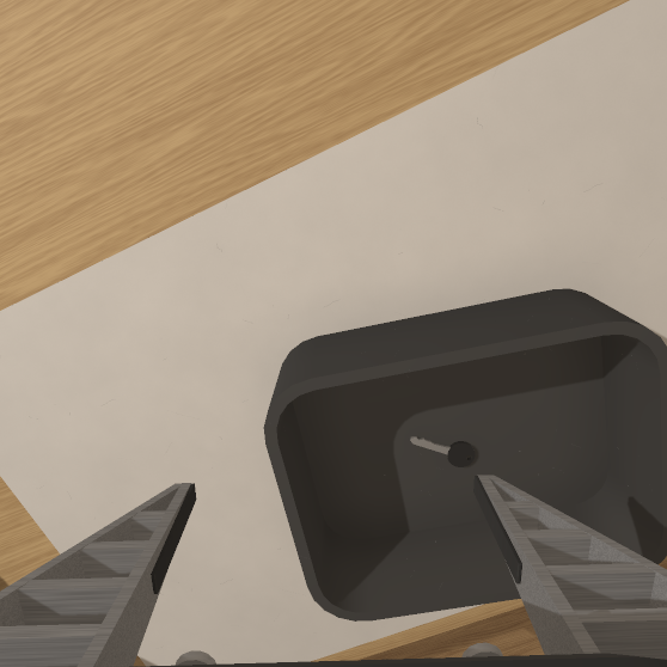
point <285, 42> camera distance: 0.292 m.
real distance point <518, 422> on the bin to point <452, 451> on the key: 0.05 m.
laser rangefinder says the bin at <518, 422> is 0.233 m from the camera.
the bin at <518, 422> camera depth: 0.233 m.
